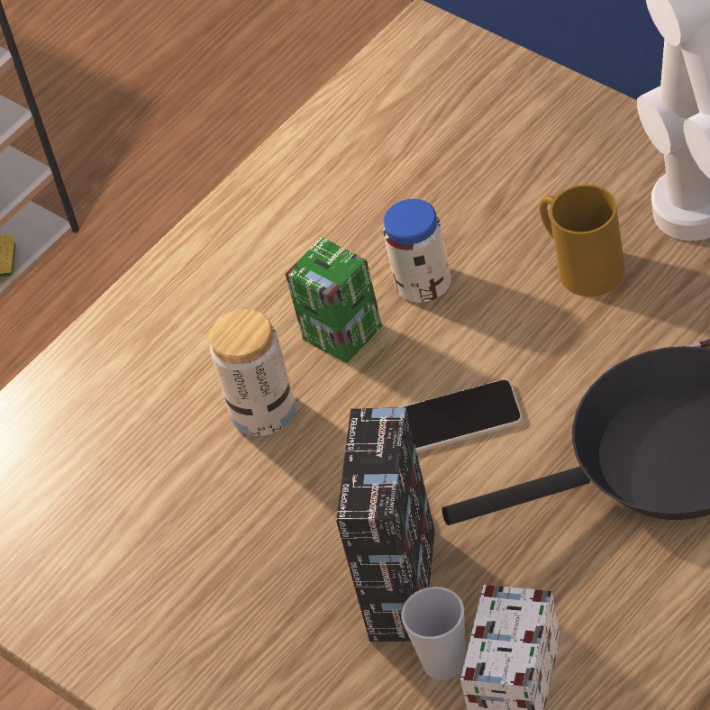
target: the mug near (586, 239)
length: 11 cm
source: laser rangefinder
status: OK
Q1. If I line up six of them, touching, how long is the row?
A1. It works out to 66 cm.

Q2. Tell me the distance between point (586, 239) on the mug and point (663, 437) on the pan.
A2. It comes to 21 cm.

